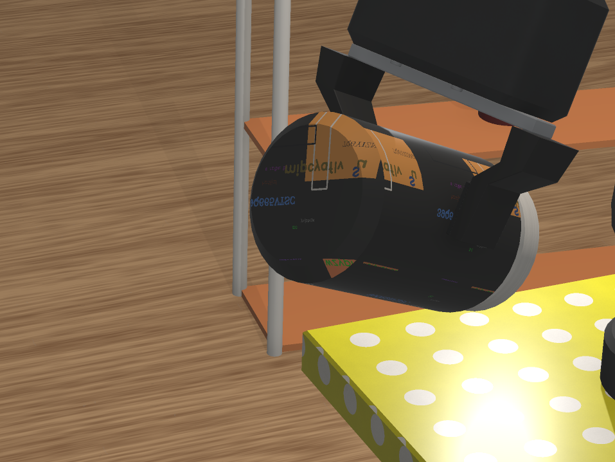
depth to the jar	79.2cm.
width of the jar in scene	6.6cm.
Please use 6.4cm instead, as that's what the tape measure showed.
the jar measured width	6.4cm.
